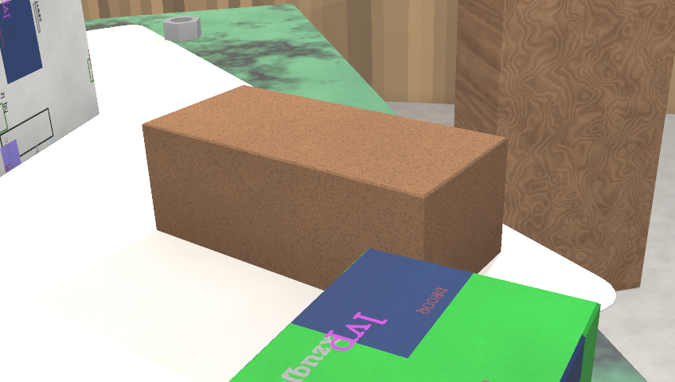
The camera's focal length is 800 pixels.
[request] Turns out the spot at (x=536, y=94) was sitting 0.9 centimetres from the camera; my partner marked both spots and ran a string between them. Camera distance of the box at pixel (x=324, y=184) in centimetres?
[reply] around 32 centimetres
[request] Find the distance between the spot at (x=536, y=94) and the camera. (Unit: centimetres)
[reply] About 162 centimetres, going by the photo. Is 0.9 centimetres a typo?
